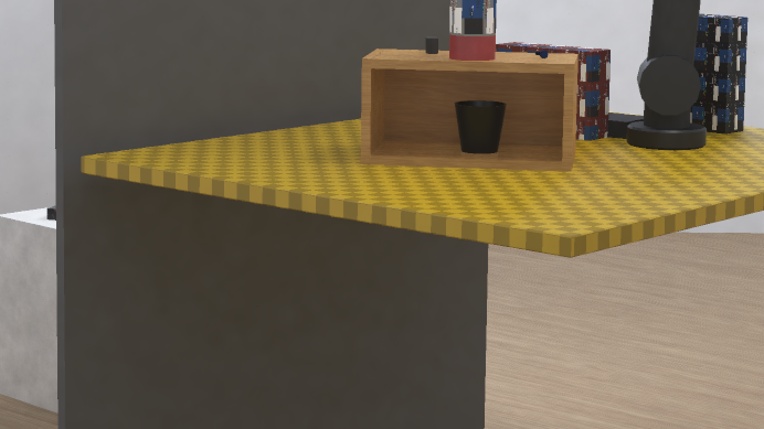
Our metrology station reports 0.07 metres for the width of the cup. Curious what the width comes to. 0.07 metres
